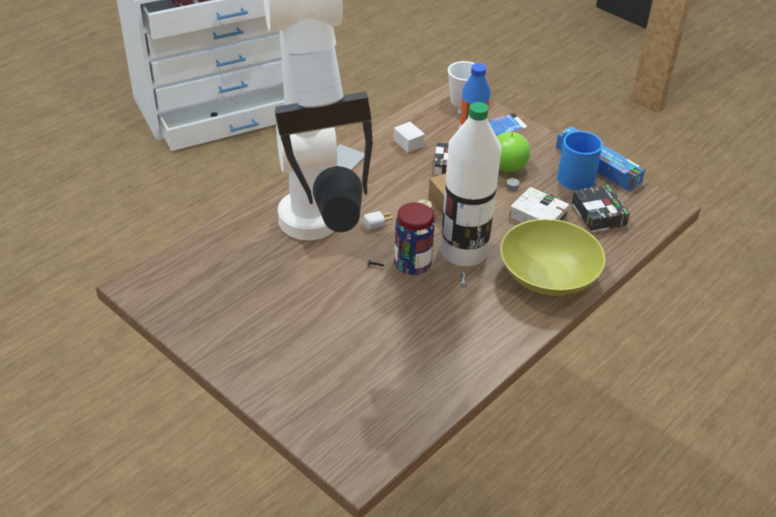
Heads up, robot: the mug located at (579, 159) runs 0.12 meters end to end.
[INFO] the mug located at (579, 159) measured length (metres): 0.12
